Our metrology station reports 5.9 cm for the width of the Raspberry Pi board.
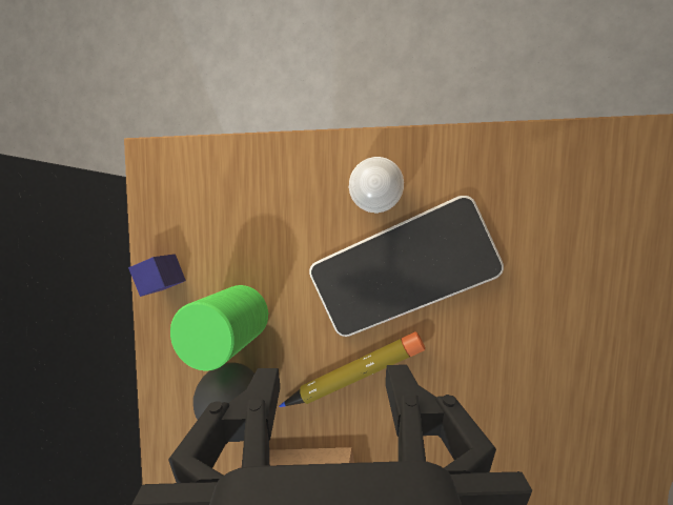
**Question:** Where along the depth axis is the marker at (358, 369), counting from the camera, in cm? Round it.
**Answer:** 25

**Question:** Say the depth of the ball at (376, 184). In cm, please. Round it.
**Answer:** 21

